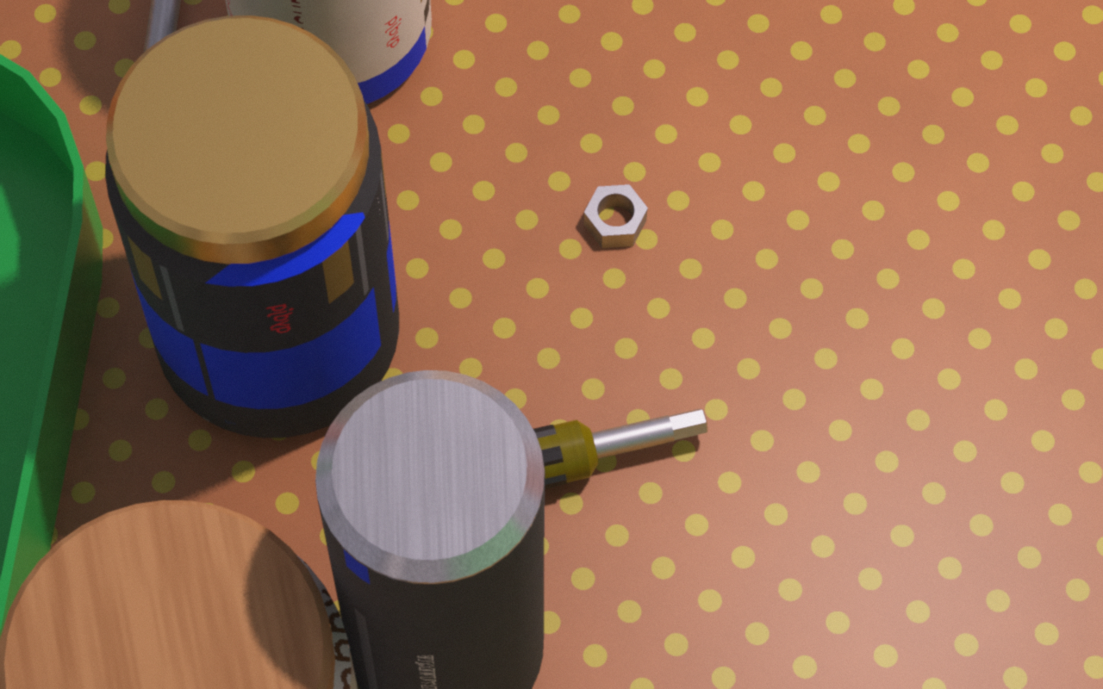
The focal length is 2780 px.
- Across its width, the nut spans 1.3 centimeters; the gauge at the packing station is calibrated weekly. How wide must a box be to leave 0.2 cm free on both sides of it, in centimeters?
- Going by the figure you gave, it's 1.7 cm.
